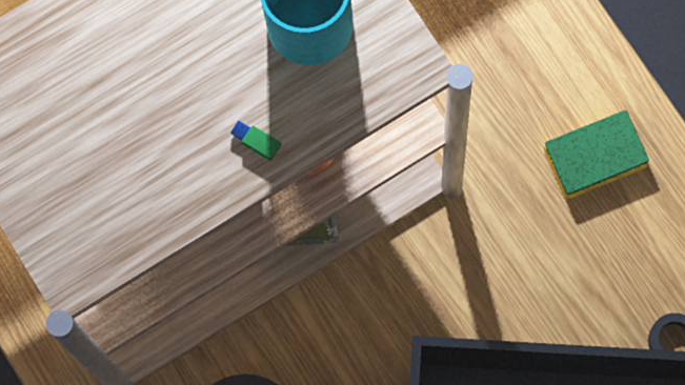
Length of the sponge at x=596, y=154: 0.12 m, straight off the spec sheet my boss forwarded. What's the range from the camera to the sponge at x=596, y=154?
Depth: 2.72 m.
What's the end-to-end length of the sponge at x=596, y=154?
It's 0.12 m, as stated.
